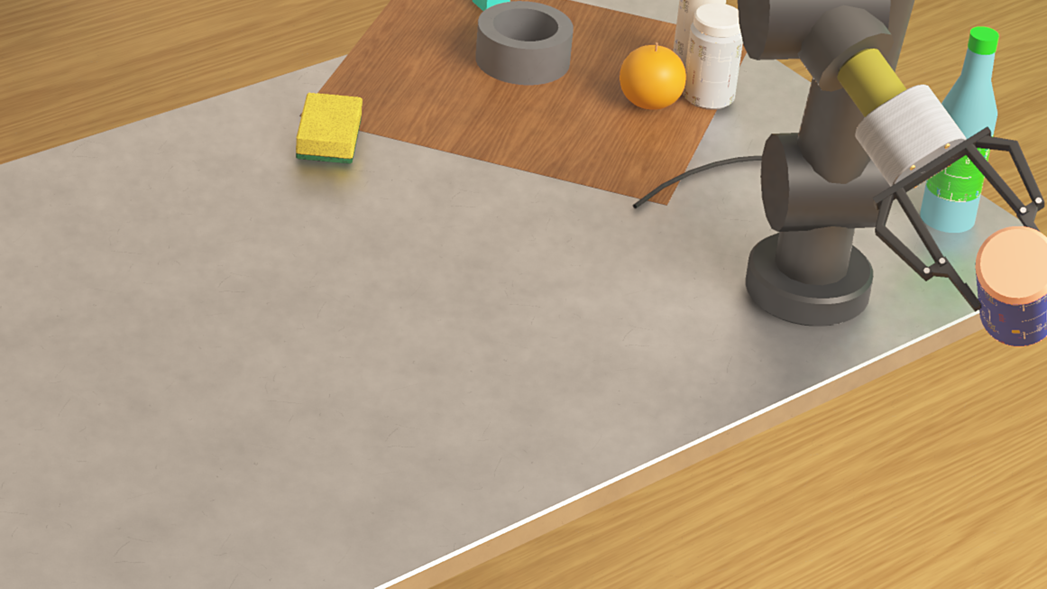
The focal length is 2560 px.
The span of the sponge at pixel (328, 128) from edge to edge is 0.06 meters.
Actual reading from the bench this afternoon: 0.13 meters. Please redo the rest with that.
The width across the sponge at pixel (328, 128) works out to 0.13 meters.
